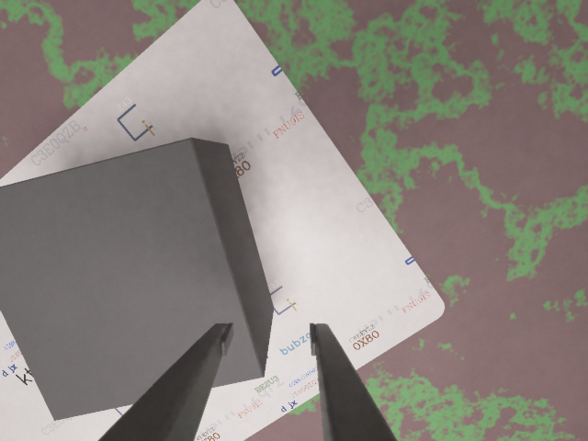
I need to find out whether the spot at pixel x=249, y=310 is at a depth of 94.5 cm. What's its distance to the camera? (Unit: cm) 16.2 cm
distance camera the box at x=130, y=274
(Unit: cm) 14.8 cm
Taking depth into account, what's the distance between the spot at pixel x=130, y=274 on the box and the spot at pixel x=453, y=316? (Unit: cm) 23.1 cm
